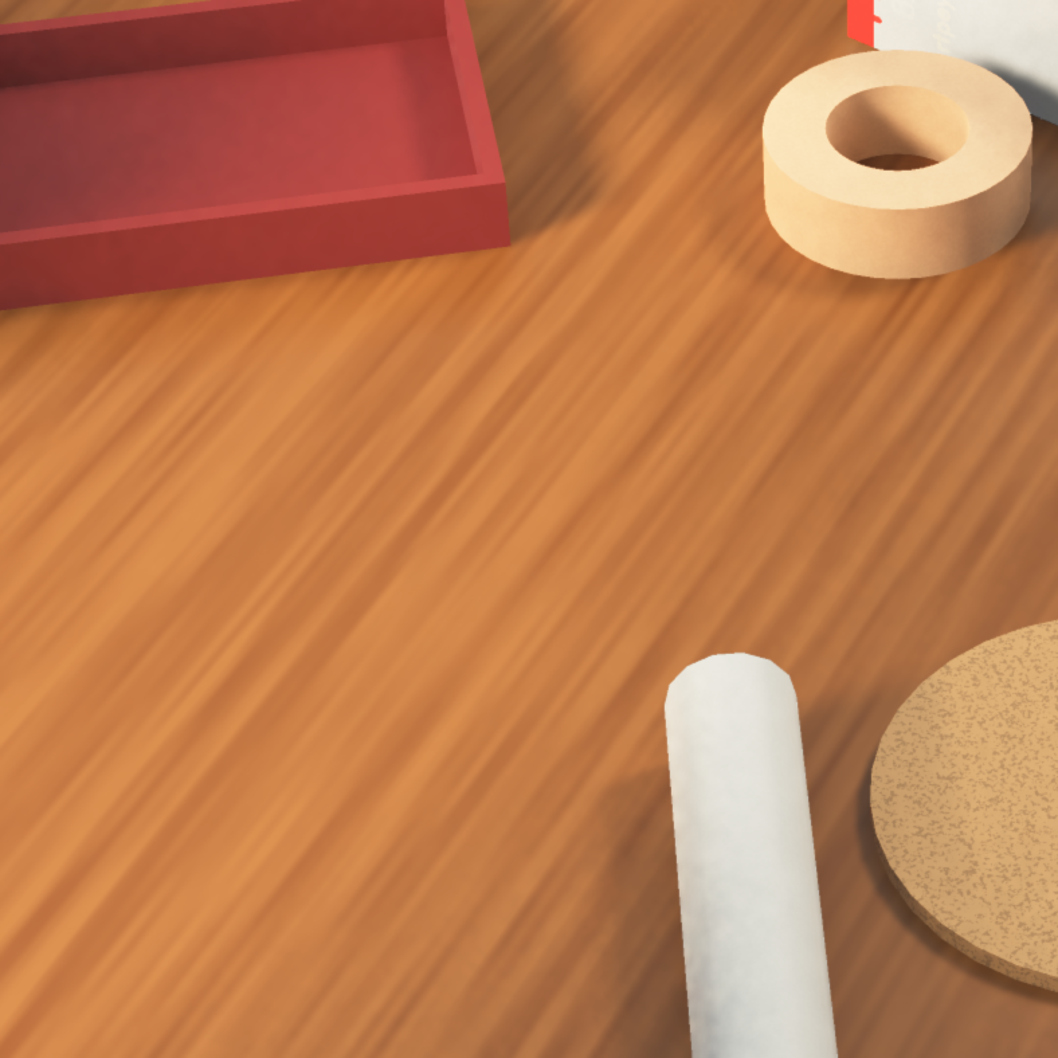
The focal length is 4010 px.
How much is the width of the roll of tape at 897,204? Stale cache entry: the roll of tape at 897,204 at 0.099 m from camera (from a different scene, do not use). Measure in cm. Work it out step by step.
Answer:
Distance from the camera ≈ 87.6 cm
Endpoints: (764, 164), (1030, 164)
Span in pixels = 1030 − 764 = 266 px
Actual span = distance from the camera × span in pixels ÷ focal length = 87.6 × 266 ÷ 4010 = 5.8 cm
